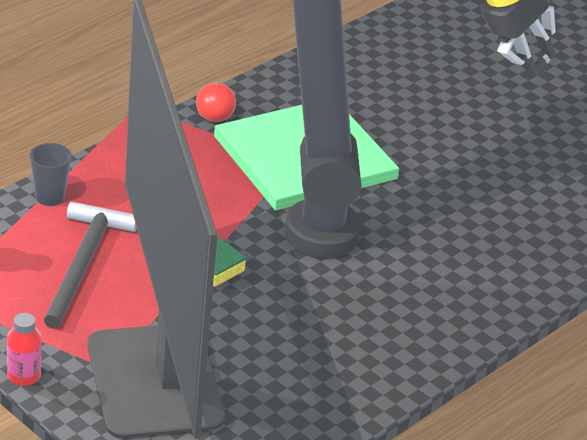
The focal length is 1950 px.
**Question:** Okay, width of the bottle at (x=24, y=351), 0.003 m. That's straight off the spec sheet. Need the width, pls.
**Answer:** I think there's been a mix-up: it looks like 0.05 m, not 0.003 m.

